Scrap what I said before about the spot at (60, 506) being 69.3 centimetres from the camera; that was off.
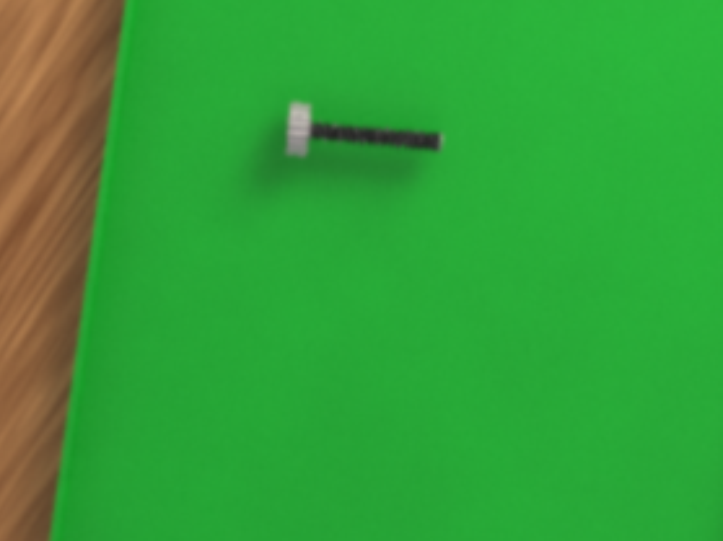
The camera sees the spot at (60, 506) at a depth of 39.1 centimetres.
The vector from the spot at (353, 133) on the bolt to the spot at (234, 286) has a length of 5.6 centimetres.
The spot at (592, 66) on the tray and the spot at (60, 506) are 19.3 centimetres apart.
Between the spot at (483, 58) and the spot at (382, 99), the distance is 3 centimetres.
